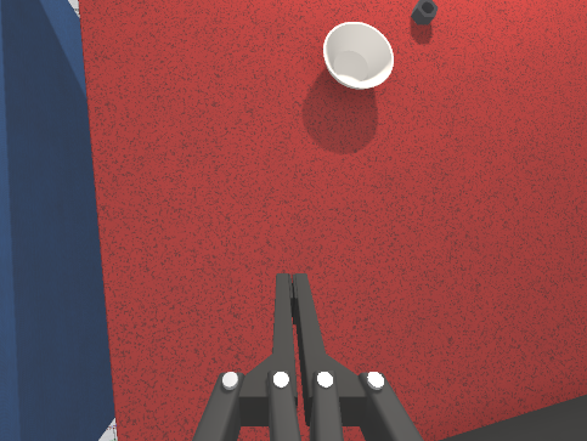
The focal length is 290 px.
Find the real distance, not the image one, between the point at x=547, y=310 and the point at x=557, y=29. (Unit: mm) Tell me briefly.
It comes to 476 millimeters.
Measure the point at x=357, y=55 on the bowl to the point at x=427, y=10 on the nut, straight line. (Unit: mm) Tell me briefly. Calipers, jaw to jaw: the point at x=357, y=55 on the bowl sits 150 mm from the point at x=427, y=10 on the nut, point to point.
That's given as 150 millimeters.
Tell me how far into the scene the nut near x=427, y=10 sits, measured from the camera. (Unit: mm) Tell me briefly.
That's 464 millimeters.
